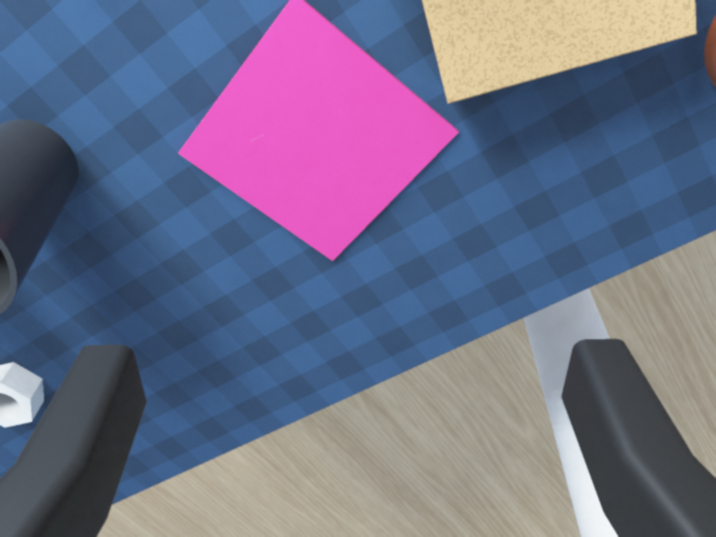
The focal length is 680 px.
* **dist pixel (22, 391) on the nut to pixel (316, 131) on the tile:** 277mm
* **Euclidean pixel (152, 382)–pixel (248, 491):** 1375mm
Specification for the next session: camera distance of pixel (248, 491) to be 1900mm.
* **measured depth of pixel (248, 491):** 1749mm
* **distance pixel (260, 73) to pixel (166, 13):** 53mm
